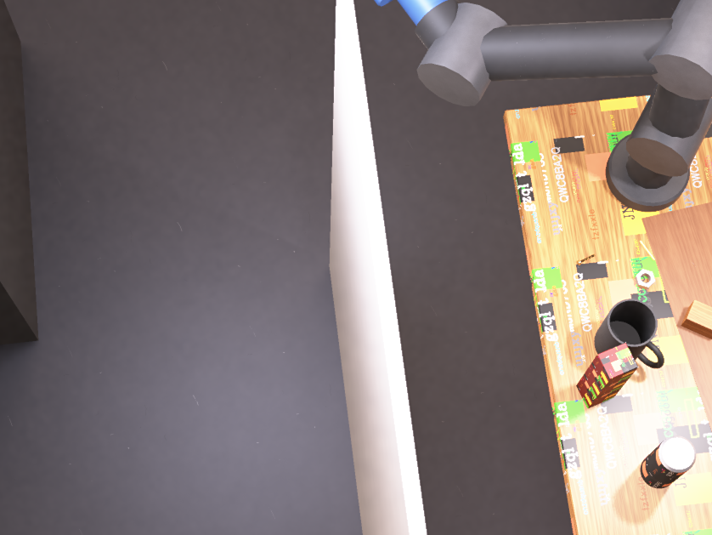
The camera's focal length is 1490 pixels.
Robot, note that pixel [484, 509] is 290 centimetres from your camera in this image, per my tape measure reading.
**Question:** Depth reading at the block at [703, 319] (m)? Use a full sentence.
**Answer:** The distance from the camera to the block at [703, 319] is 2.24 m.

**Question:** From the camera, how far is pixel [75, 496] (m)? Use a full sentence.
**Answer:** Pixel [75, 496] has a depth from the camera of 2.89 m.

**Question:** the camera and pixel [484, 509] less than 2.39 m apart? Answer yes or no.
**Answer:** no

